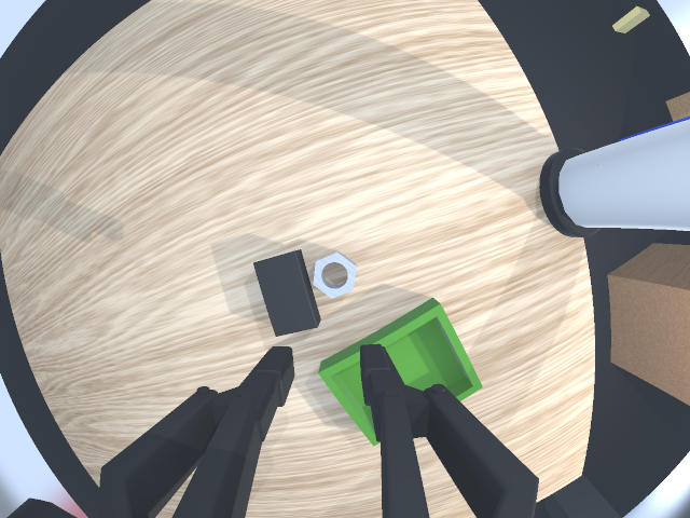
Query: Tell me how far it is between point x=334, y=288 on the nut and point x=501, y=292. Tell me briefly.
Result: Estimated: 15 cm.
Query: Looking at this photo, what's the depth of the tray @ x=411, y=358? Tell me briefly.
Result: Estimated at 24 cm.
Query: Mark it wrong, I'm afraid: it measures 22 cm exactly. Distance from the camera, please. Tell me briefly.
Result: You said it's 22 cm.
